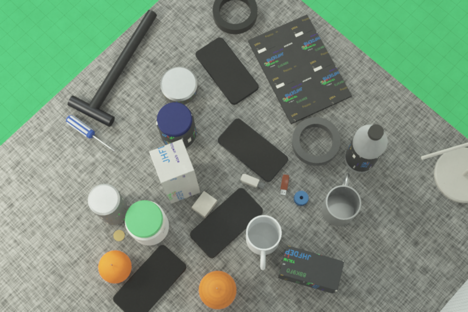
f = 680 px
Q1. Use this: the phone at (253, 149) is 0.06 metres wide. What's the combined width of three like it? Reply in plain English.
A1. Going by the figure you gave, it's 0.18 metres.

